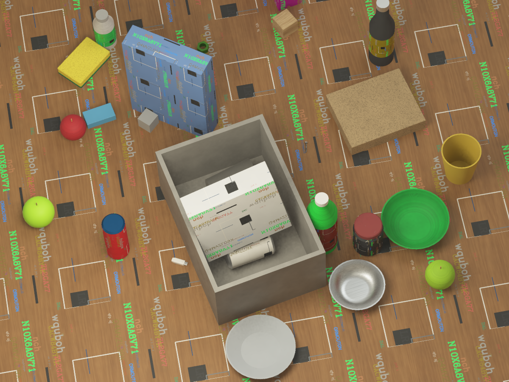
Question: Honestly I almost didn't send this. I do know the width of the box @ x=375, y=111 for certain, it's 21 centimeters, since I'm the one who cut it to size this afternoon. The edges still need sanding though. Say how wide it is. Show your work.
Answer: Actual size = 21.0 cm, as given
Answer: 21.0 cm
